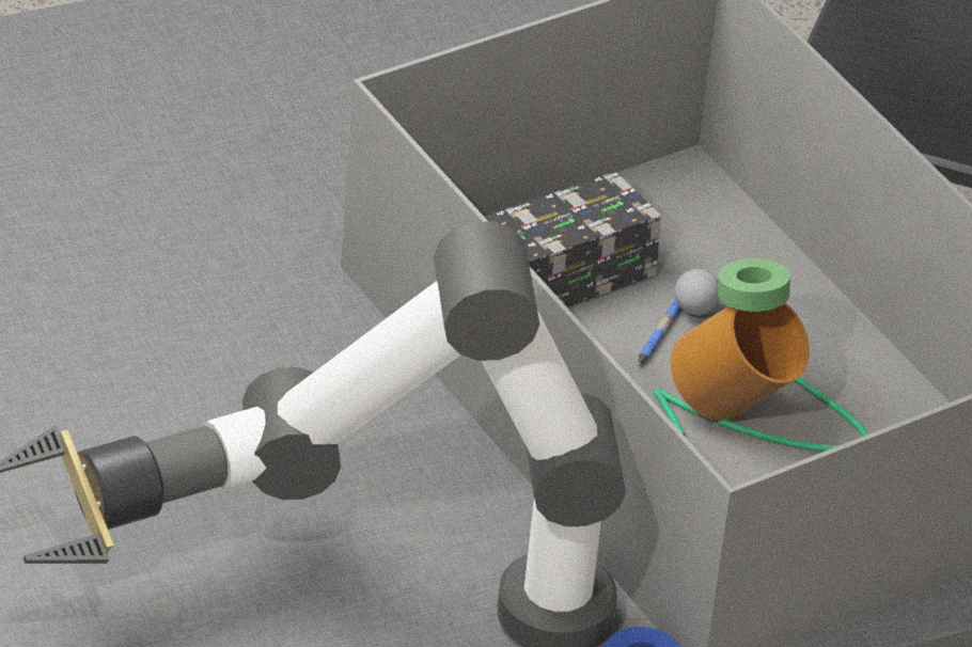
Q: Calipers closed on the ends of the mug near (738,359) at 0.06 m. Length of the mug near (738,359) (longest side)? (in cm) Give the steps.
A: Physical span ≈ 6.0 cm, as given
No estimate is needed, so the answer is 6.0 cm.
